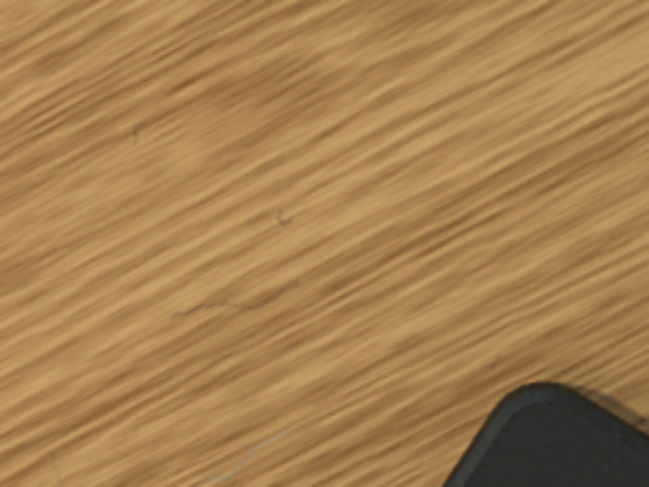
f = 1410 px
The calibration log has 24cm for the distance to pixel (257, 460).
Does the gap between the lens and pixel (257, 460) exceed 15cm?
yes
